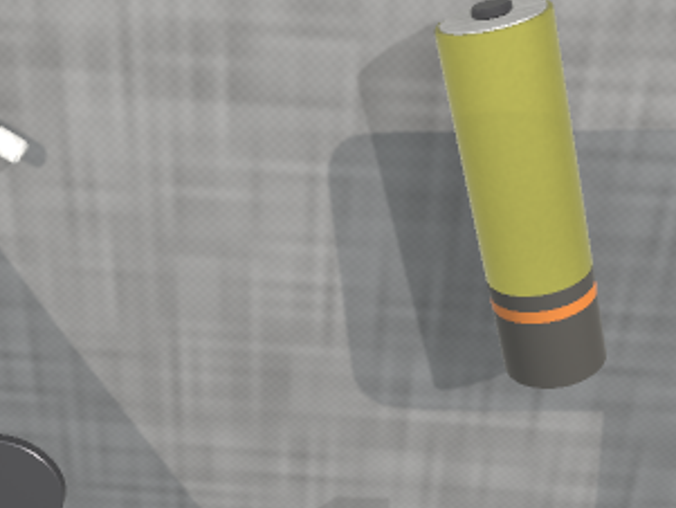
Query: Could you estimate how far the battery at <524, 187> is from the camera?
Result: 4.6 in.
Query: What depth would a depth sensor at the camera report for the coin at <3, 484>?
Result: 6.2 in.
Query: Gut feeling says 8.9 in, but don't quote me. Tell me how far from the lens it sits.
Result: 6.2 in.
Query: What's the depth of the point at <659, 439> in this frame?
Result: 5.9 in.
